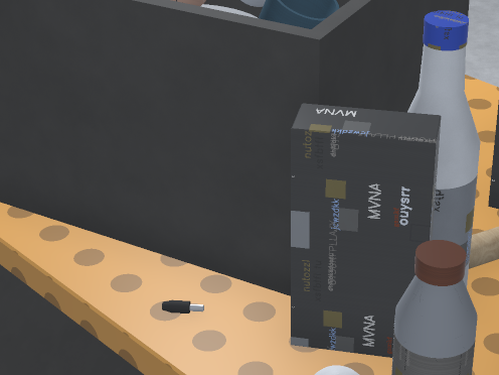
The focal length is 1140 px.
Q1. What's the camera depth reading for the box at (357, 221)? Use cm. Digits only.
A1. 76.9

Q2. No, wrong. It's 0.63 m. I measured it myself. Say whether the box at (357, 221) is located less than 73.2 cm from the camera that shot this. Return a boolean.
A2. True

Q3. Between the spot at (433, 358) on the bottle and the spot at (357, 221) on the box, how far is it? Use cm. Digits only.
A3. 9.9

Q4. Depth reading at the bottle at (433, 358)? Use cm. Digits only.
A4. 56.1

